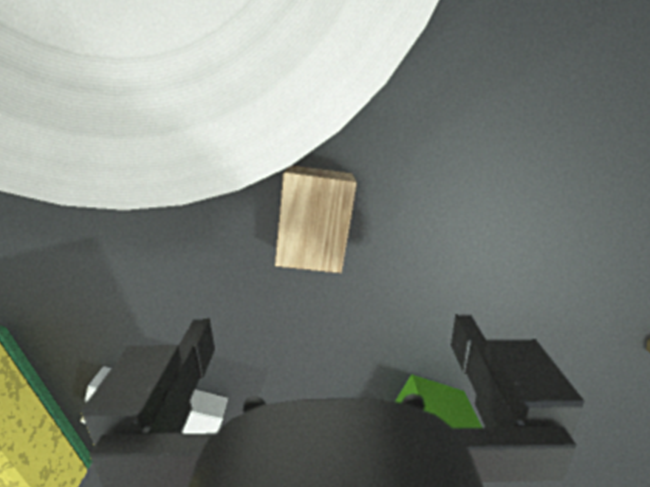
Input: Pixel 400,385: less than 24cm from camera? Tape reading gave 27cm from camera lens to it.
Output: No
